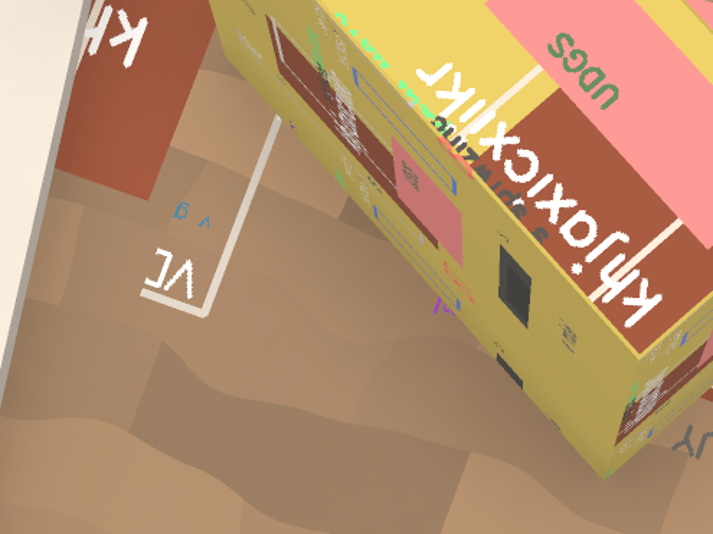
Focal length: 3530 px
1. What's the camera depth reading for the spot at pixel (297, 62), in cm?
85.8 centimeters
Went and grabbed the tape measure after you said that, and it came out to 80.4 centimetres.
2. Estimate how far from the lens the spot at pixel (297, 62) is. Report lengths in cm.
80.4 centimeters
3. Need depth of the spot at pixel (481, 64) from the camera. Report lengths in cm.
70.7 centimeters
